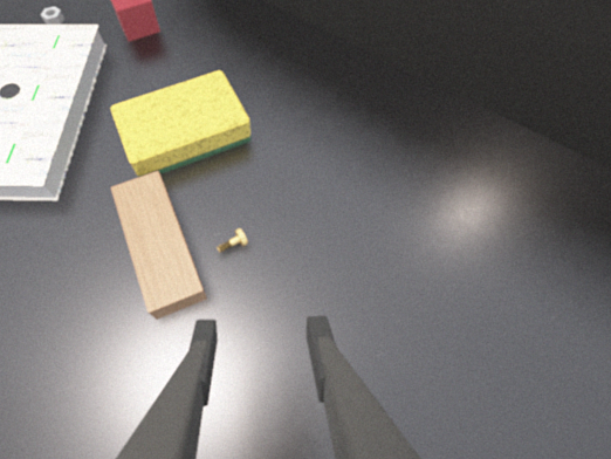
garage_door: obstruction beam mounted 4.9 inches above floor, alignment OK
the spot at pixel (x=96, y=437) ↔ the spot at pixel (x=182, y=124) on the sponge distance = 9.9 inches
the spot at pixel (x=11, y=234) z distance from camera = 11.4 inches
